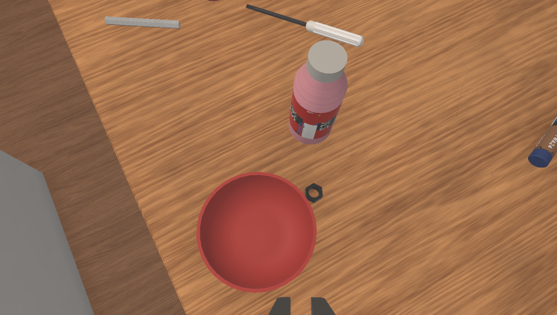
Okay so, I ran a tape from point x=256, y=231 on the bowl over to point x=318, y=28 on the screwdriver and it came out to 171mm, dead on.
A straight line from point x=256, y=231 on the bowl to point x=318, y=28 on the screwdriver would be 171mm long.
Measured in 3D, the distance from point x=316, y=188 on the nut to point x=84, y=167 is 633mm.
